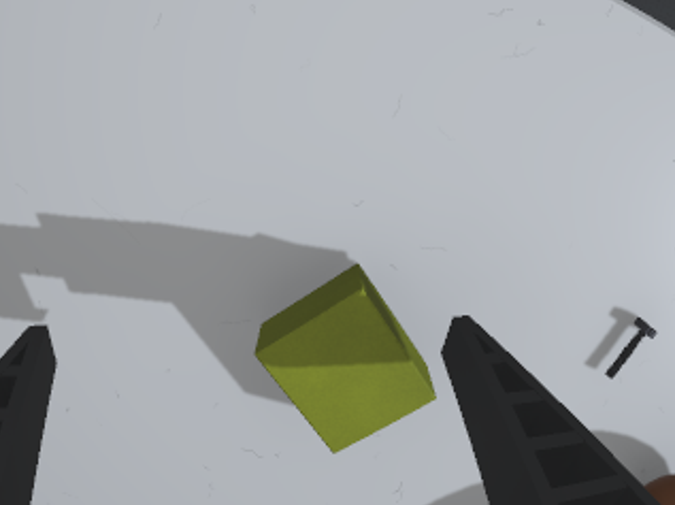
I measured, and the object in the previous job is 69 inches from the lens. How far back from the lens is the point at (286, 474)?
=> The camera is 6.6 inches from the point at (286, 474).
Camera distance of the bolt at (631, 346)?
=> The depth is 5.9 inches.
